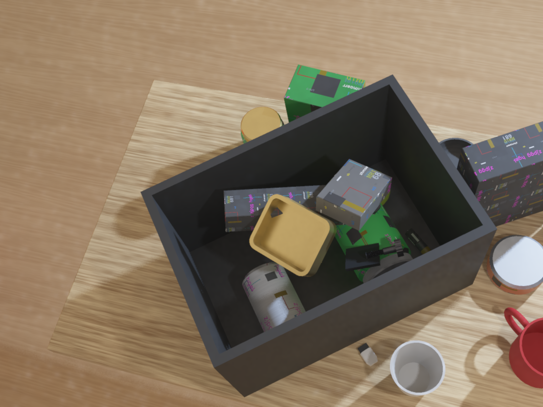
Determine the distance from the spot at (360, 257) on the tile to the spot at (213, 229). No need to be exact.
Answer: around 10 in
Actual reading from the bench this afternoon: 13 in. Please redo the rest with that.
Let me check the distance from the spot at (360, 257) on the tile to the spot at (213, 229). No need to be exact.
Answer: 13 in
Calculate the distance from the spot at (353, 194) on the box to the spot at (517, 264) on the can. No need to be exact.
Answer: around 15 in
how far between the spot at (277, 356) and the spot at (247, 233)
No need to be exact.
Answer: around 14 in
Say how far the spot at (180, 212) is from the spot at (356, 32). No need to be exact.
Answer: around 67 in
